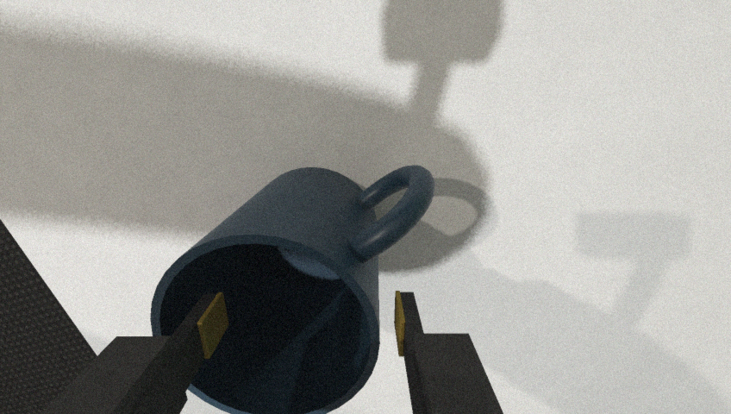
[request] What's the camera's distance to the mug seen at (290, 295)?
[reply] Roughly 0.185 metres.
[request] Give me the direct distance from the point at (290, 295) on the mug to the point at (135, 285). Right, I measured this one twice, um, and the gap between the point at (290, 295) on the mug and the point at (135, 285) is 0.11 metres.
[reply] 0.11 metres.
